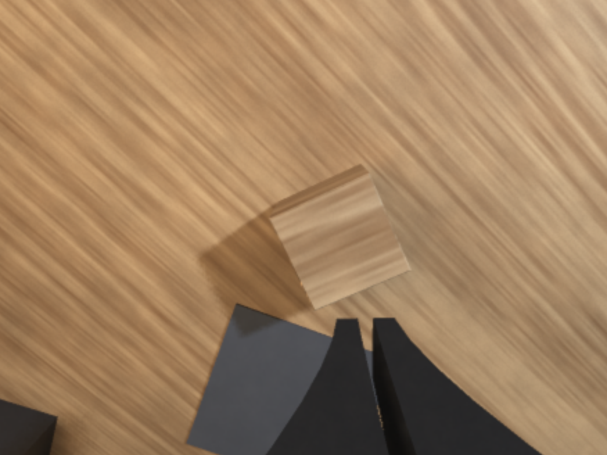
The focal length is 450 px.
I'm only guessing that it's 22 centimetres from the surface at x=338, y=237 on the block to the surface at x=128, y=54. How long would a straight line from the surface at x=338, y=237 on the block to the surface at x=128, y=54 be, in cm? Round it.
The straight-line distance between the surface at x=338, y=237 on the block and the surface at x=128, y=54 is 15 centimetres.
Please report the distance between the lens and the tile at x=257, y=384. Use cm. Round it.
The z-distance from the camera to the tile at x=257, y=384 is 27 centimetres.
